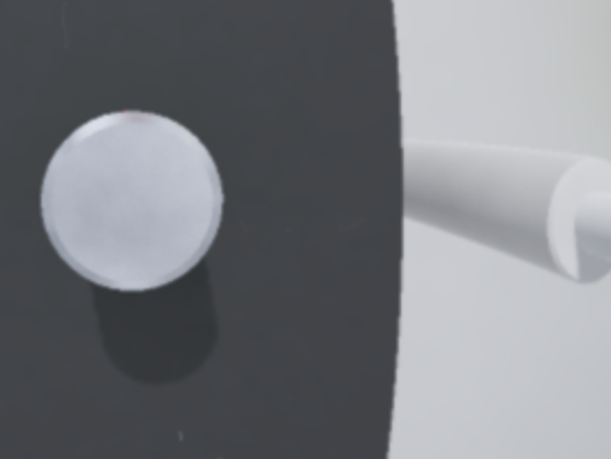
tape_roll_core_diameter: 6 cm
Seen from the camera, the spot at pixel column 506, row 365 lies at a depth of 143.2 cm.
